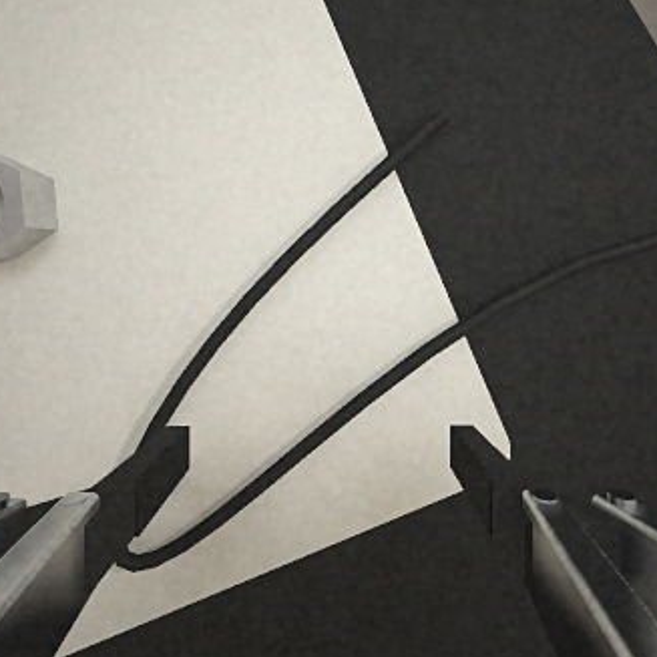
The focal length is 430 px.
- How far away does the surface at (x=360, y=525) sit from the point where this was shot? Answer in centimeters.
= 20.9
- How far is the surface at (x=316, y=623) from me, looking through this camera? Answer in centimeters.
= 21.9
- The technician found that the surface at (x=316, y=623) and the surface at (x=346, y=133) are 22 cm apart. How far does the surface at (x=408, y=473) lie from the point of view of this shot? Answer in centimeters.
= 20.1
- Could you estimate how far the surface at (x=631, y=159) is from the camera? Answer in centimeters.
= 17.1
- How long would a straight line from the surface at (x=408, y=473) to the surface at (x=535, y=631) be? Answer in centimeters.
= 9.3
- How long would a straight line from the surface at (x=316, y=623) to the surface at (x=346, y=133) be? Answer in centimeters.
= 22
